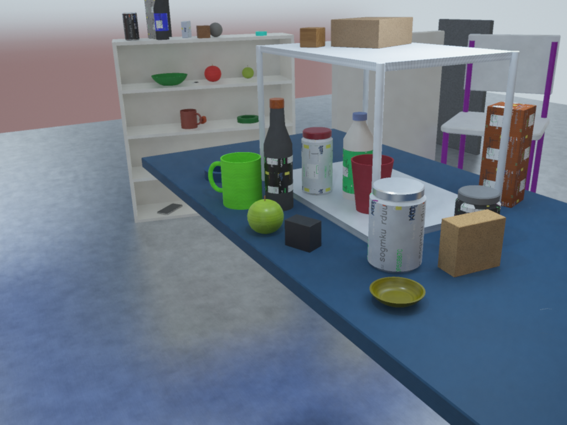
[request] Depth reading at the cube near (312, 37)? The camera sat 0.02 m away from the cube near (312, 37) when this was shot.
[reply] I think there's been a mix-up: it looks like 1.169 m, not 0.02 m.
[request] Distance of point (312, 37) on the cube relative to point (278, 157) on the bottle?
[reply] about 0.268 m
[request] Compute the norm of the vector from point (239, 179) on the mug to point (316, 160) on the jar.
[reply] about 0.171 m
